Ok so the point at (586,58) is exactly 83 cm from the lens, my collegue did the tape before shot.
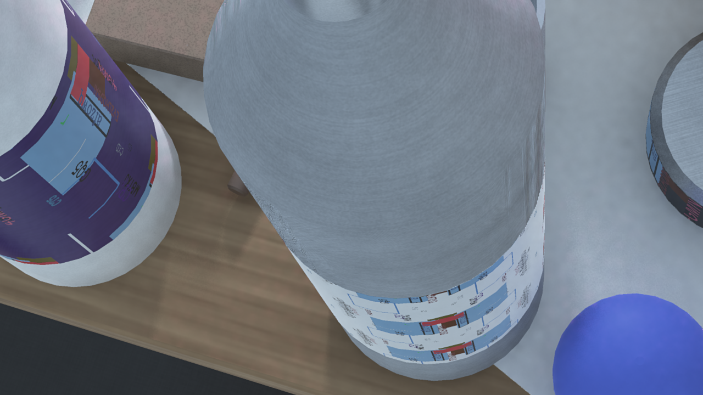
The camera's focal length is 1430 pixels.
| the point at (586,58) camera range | 83 cm |
